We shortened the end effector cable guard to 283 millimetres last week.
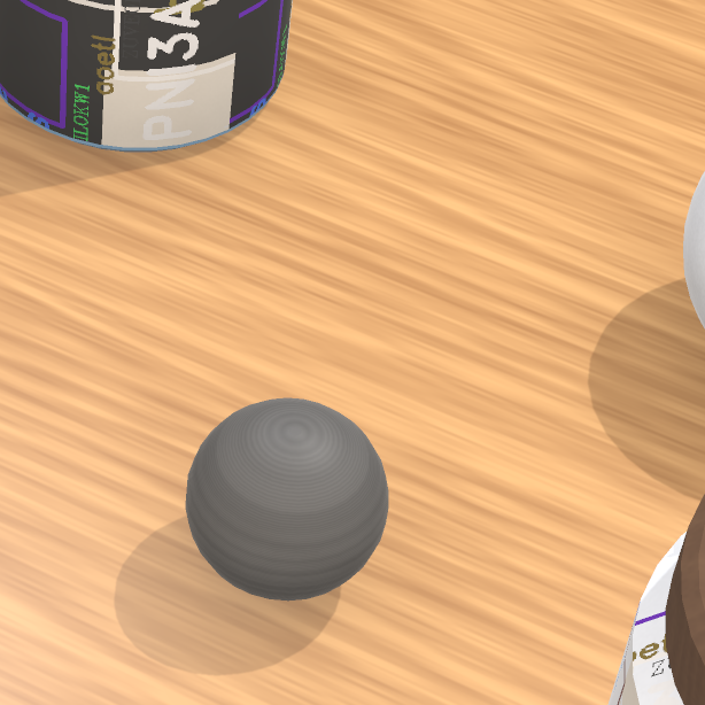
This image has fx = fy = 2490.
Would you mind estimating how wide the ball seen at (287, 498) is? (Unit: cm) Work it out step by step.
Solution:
Depth ≈ 48.0 cm
Edge pixels: (186, 490), (387, 507)
Apparent size = sqrt((387 - 186)^2 + (507 - 490)^2) = 202 px
True size = depth * apparent size / focal length = 48.0 * 202 / 2490 = 3.9 cm
